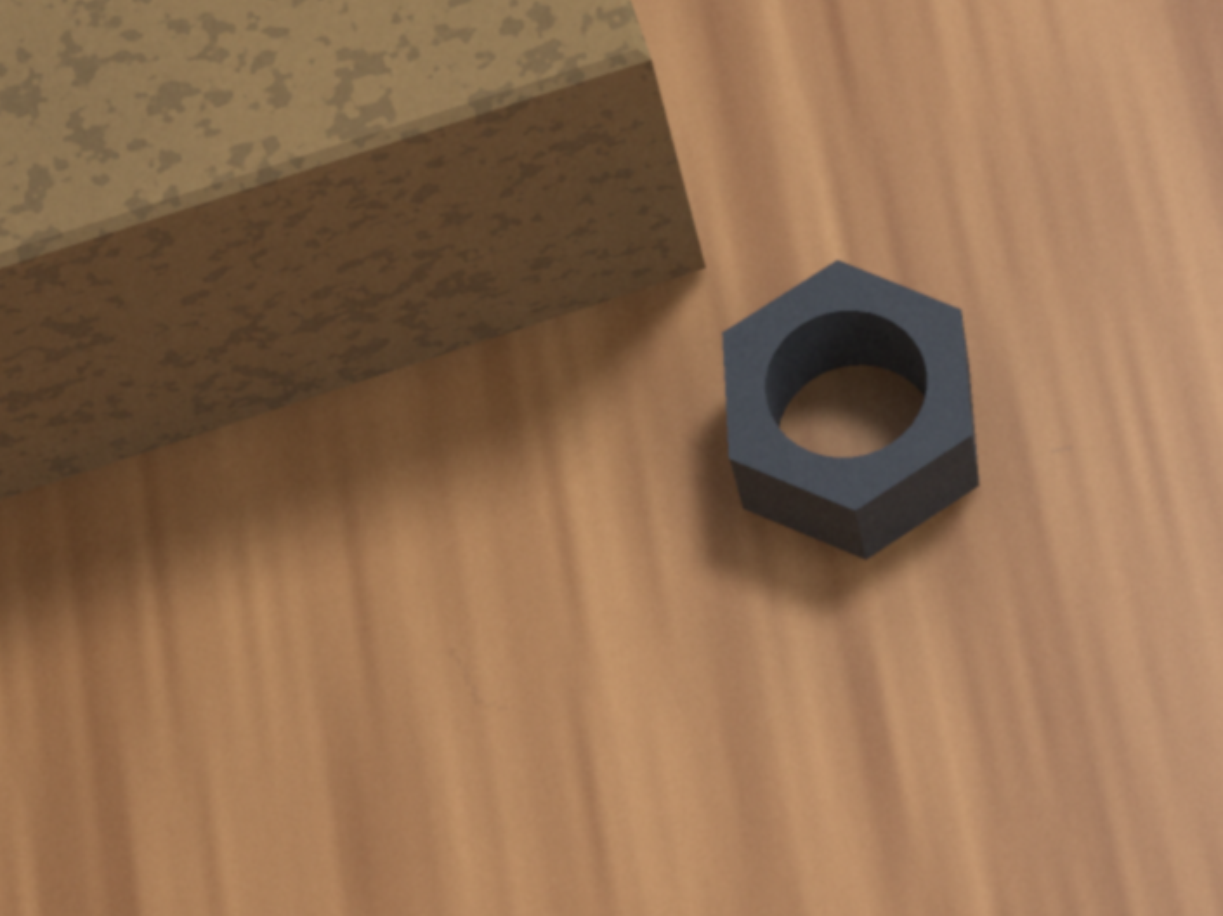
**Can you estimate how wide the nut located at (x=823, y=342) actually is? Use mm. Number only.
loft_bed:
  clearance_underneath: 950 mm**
19

